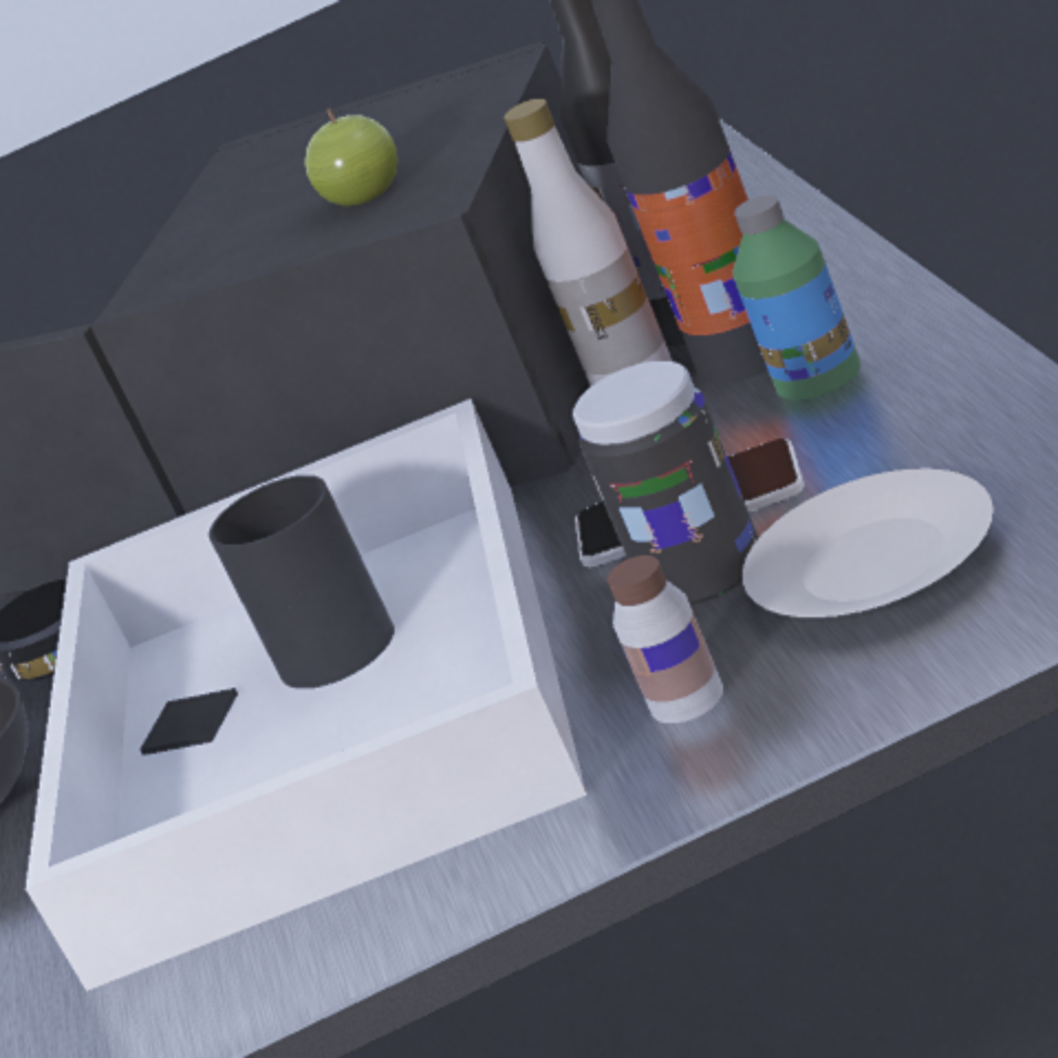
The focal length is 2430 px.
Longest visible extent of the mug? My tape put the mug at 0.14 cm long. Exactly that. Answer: That 0.14 cm doesn't fit this picture. I'd estimate 0.14m.
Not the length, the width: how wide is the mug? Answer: 0.08m
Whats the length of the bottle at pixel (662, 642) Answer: 0.1m
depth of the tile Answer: 1.56m
